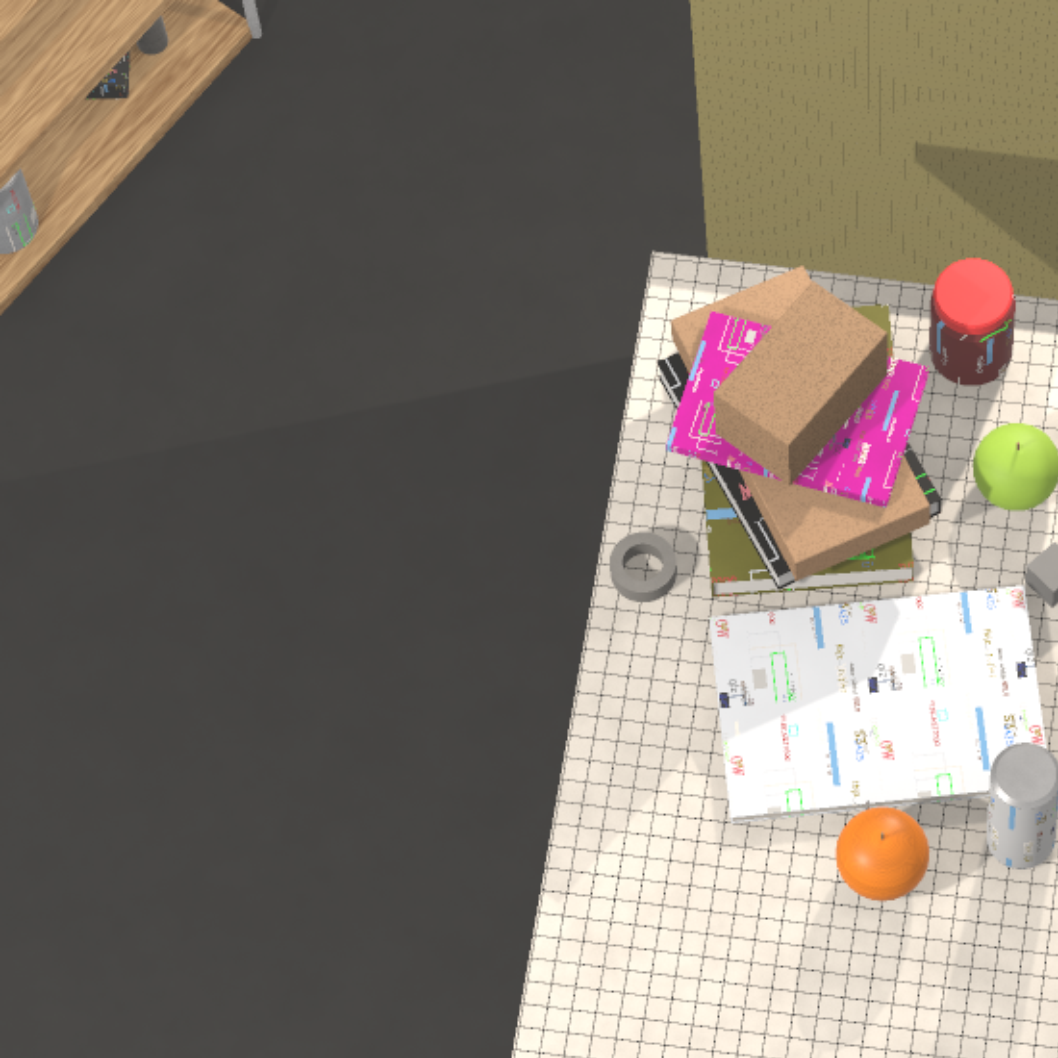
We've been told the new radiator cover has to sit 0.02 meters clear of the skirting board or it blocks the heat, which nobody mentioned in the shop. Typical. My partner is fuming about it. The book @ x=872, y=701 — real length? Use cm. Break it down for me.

Distance from the camera ≈ 352.3 cm
Opposite edges: (719, 720), (1037, 687)
Apparent span = √((1037 − 719)² + (720 − 687)²) = 320 px
Focal length ≈ 4540 px
Real span = distance from the camera × apparent span ÷ focal length = 352.3 × 320 ÷ 4540 = 24.8 cm
